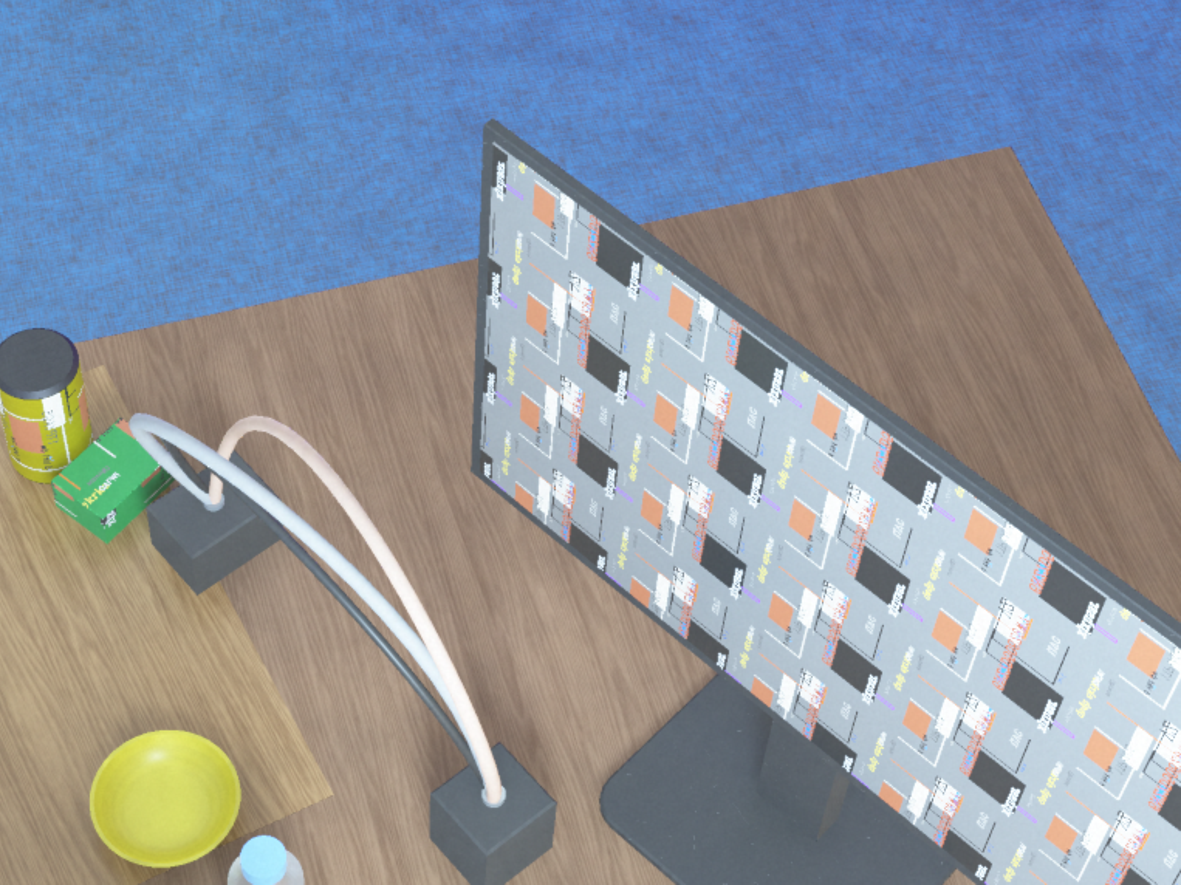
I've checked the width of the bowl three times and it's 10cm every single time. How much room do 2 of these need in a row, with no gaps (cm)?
20cm
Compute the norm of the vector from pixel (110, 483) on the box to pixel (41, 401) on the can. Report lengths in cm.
9cm
